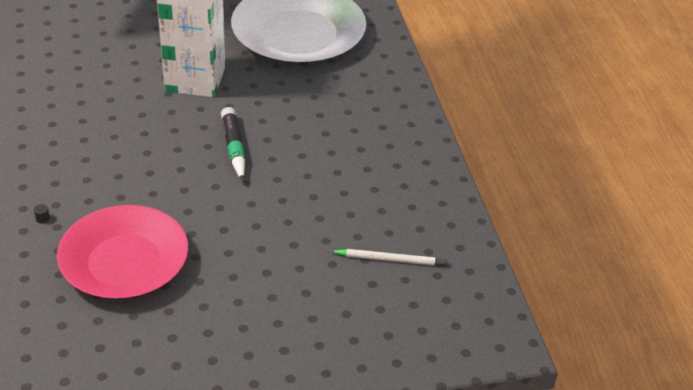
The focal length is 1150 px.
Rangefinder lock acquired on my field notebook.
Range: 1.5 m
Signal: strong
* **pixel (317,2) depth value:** 1.65 m
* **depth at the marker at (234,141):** 1.41 m
